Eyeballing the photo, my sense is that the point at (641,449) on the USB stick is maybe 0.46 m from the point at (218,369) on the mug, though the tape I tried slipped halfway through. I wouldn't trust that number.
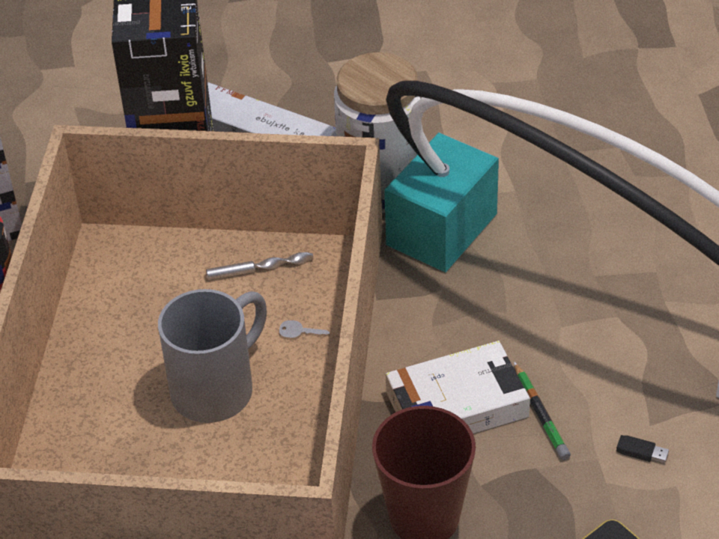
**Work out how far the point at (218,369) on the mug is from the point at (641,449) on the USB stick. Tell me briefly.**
My estimate is 0.36 m.

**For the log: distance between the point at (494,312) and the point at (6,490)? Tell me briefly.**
approx 0.48 m

